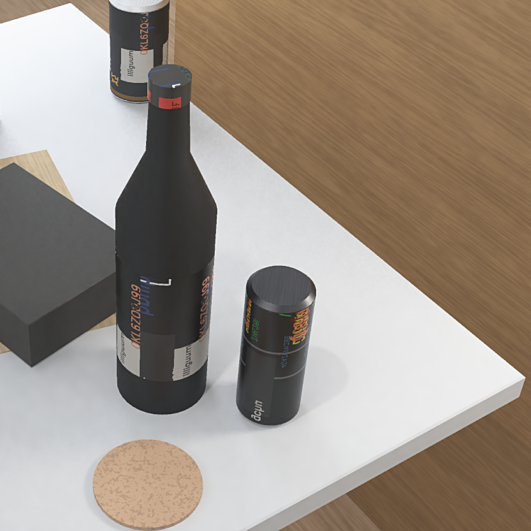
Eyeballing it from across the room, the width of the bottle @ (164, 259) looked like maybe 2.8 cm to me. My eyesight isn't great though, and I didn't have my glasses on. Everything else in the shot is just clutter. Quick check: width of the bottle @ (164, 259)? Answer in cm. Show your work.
Distance from the camera ~ 84.1 cm
Endpoints: (115, 239), (215, 239)
Size in the image = 215 - 115 = 100 px
Focal length ~ 1140 px
Actual size = distance from the camera * size in the image / focal length = 84.1 * 100 / 1140 = 7.4 cm
